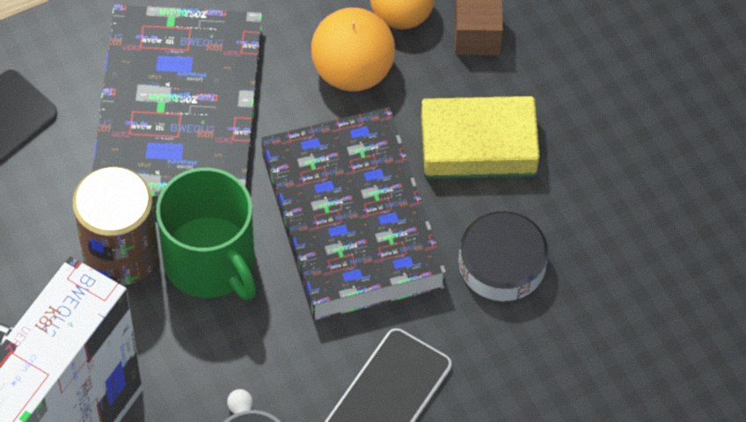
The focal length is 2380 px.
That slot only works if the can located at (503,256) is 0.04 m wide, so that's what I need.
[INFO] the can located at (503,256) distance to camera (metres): 2.29
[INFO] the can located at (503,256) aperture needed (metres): 0.08
